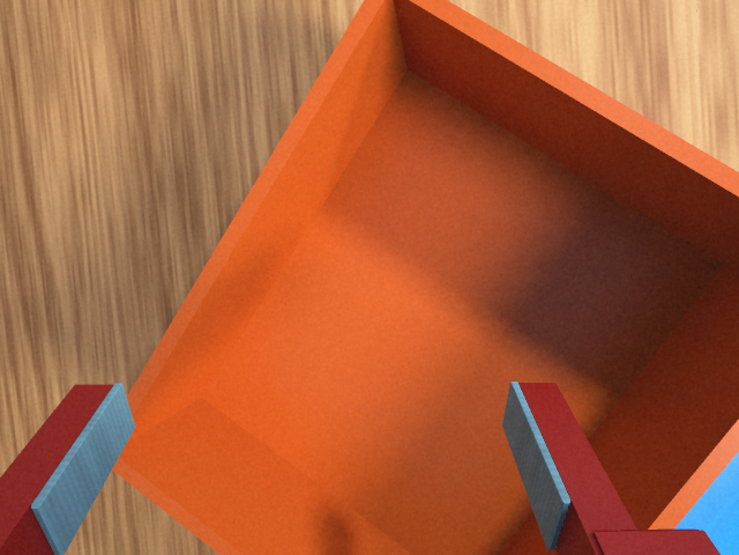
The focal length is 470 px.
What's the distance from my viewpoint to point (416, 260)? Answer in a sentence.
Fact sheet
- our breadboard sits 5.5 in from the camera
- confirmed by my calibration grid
Point (416, 260) sits about 8.1 in away.
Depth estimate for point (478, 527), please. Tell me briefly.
Around 8.2 in.
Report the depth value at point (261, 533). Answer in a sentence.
Point (261, 533) sits about 6.8 in away.
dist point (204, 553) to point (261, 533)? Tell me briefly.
Estimated: 3.4 in.
